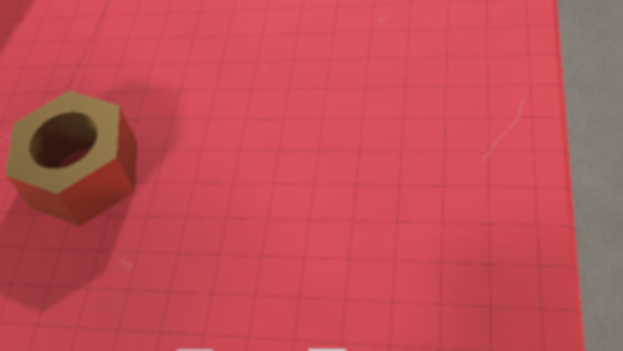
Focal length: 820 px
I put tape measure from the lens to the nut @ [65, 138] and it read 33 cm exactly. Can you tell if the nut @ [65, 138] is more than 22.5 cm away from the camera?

yes

